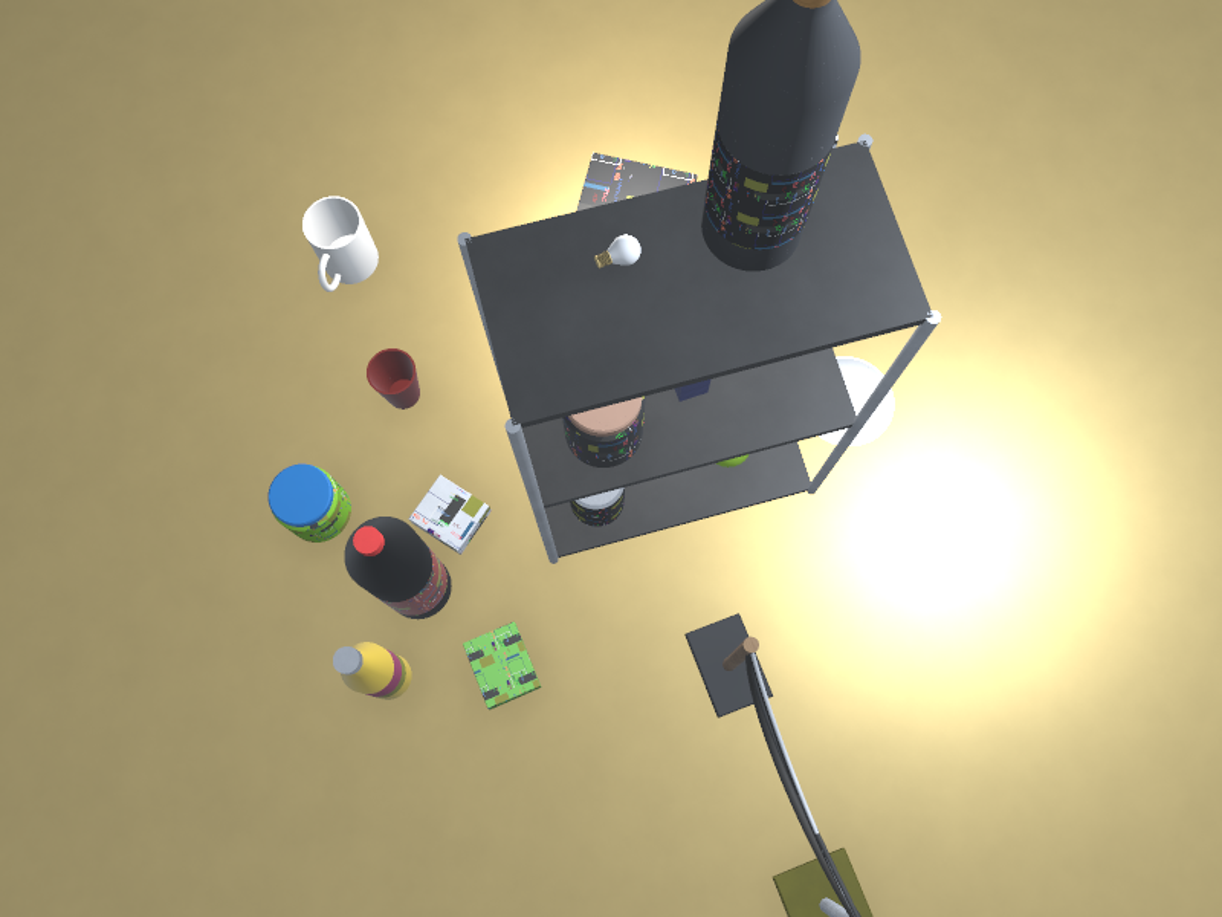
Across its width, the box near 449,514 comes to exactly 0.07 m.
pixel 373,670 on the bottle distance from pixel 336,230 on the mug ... 0.56 m
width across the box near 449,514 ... 0.07 m
